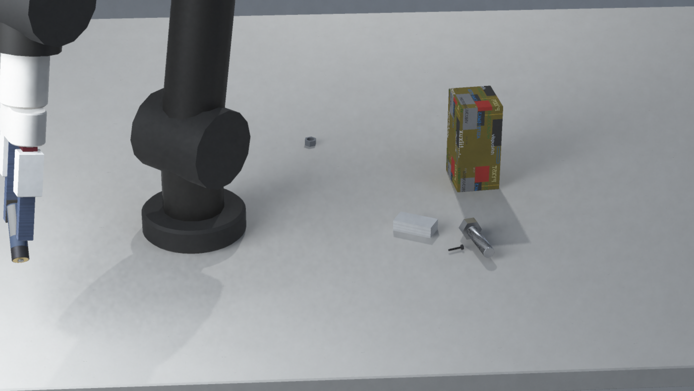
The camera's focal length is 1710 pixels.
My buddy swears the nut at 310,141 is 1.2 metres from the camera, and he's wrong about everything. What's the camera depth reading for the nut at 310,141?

2.56 metres

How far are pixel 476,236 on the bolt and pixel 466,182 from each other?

0.16 metres

